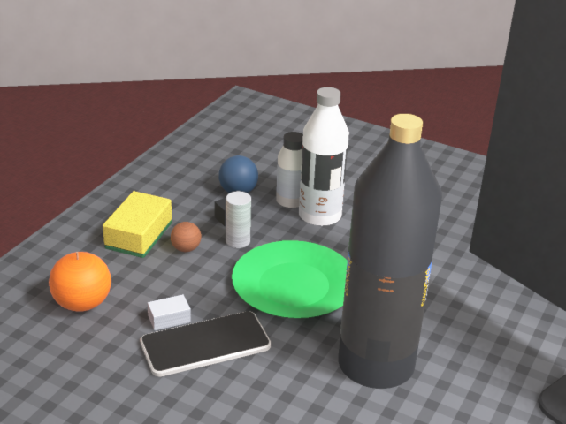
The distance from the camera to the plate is 1183 mm.
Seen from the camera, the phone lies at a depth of 1071 mm.
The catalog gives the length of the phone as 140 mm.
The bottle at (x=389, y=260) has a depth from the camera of 934 mm.
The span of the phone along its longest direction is 140 mm.
